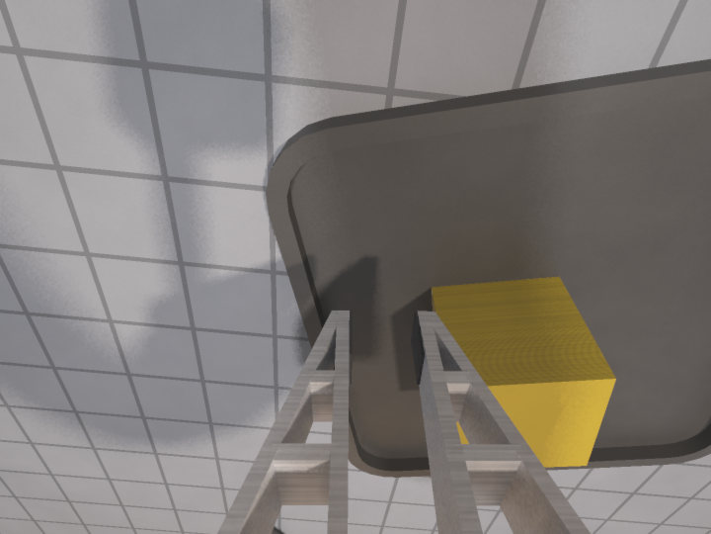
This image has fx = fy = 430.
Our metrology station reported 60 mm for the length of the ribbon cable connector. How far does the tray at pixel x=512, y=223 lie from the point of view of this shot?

roughly 160 mm

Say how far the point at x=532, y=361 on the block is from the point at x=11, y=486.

roughly 365 mm

